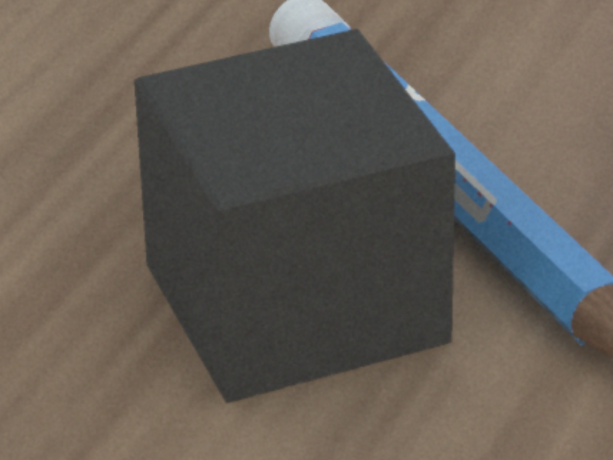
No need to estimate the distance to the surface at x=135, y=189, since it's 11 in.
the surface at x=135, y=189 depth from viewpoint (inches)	11
